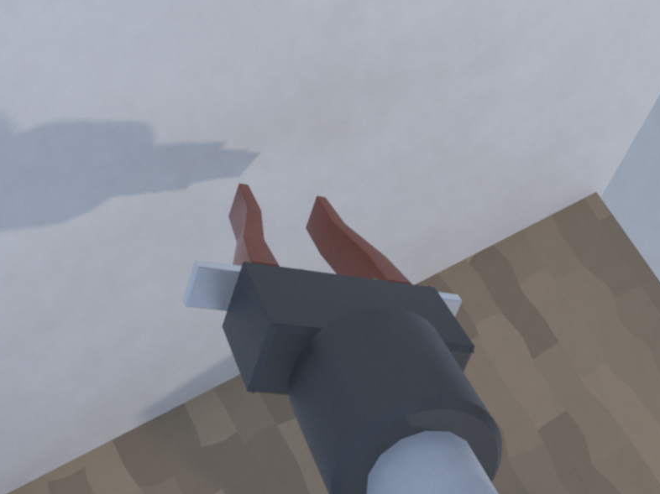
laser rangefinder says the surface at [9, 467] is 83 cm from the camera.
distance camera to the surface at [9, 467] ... 83 cm
